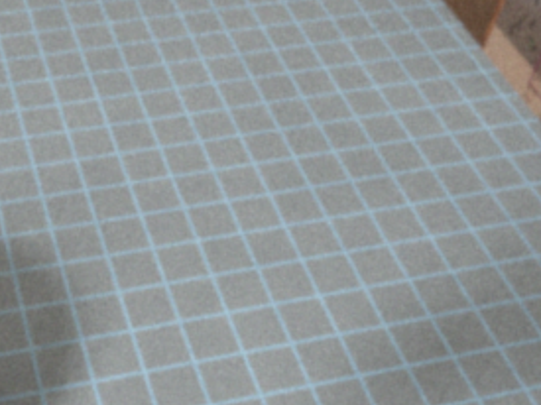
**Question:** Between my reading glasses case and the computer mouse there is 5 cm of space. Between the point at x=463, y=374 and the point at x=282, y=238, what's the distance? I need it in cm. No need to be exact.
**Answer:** Approximately 7 cm

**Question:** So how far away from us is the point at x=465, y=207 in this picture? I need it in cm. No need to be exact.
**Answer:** Approximately 33 cm

